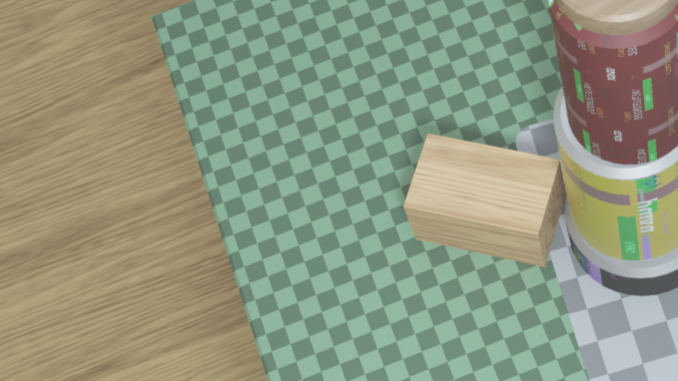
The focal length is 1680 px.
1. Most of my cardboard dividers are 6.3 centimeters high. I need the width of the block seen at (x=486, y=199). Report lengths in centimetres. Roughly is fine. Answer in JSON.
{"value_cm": 9}
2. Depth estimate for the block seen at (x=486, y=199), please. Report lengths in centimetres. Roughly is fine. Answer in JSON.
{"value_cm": 94}
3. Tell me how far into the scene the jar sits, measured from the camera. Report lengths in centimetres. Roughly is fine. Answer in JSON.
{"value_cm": 73}
